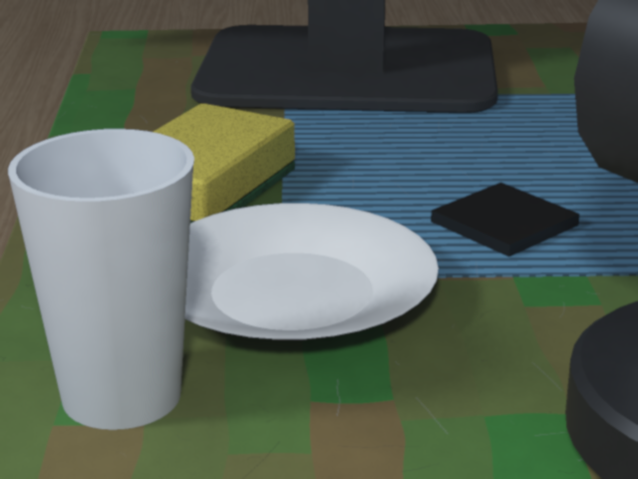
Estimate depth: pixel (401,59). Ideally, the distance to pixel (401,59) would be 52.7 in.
It's about 38.6 in away.
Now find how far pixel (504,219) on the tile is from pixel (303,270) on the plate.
I'd say 5 in.
